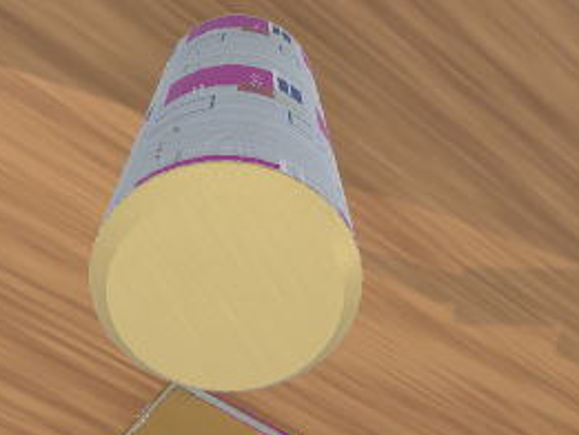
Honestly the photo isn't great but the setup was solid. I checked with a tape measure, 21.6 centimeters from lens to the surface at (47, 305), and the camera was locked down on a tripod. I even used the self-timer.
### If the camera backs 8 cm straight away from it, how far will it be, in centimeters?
29.6 cm

